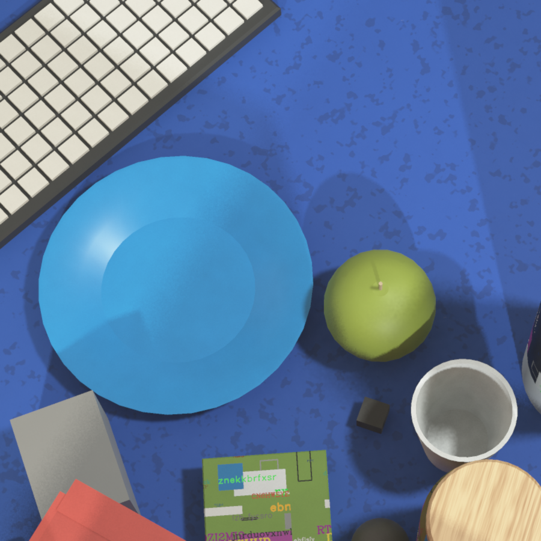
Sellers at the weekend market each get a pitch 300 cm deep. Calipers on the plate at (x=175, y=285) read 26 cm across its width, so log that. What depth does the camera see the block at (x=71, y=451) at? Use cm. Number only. 145.6
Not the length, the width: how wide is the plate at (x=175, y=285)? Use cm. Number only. 26
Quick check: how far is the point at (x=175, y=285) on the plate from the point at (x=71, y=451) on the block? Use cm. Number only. 22.1
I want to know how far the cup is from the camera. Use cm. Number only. 156.3
